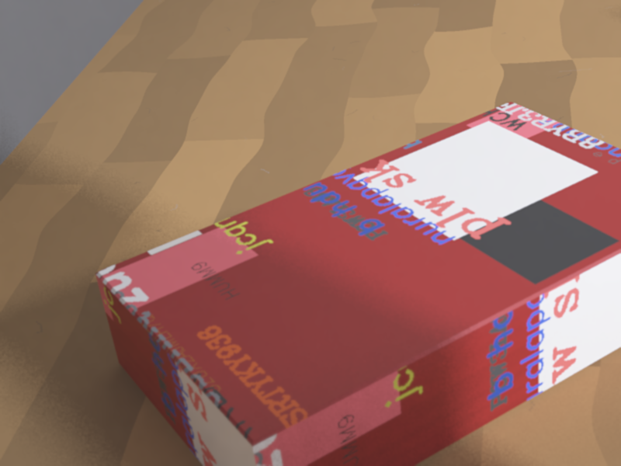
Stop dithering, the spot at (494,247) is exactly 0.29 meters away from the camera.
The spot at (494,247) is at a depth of 0.29 meters.
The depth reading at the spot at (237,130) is 0.46 meters.
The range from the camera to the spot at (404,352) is 0.25 meters.
